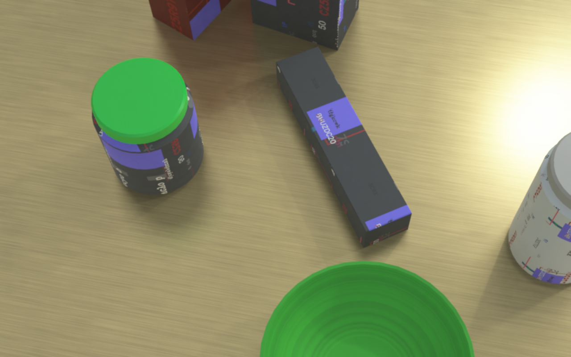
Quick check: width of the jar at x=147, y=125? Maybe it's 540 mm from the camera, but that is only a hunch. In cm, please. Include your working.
Distance from the camera ≈ 72.2 cm
Edge pixels: (103, 145), (193, 105)
Apparent span = sqrt((193 - 103)^2 + (145 - 105)^2) = 98 px
Focal length ≈ 830 px
Real span = distance from the camera * apparent span / focal length = 72.2 * 98 / 830 = 8.5 cm
